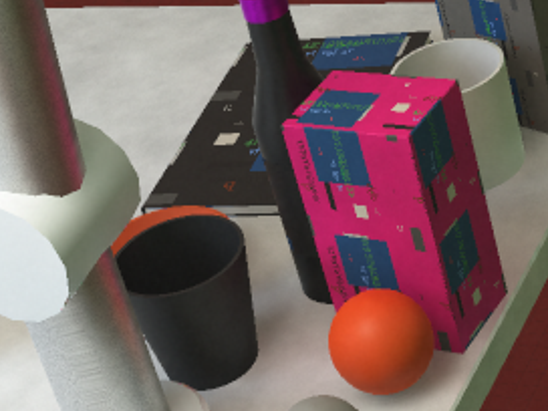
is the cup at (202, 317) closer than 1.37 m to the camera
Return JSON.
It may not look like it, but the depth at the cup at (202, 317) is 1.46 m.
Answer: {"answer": false}
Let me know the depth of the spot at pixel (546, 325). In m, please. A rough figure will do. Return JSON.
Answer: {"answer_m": 3.36}
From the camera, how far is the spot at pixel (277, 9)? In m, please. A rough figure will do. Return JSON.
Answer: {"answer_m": 1.44}
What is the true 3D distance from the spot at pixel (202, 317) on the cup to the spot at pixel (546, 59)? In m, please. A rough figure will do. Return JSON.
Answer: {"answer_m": 0.42}
